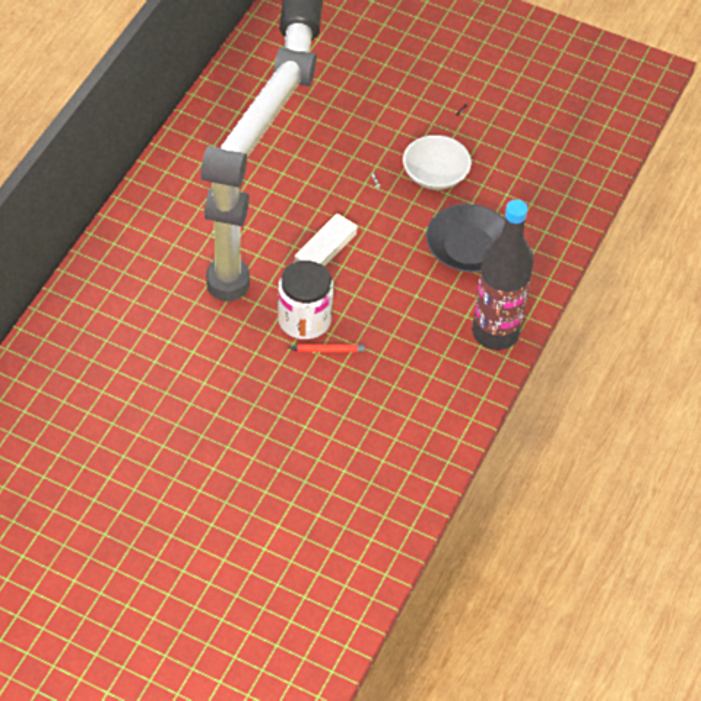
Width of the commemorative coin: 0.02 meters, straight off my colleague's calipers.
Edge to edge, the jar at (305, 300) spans 0.08 meters.
